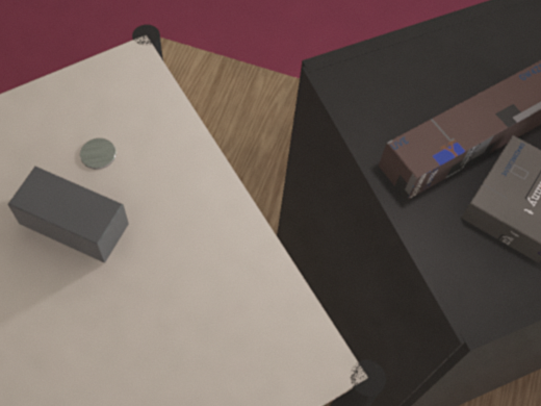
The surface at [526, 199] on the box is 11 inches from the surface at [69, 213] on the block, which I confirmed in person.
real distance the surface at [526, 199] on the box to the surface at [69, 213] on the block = 11 inches.
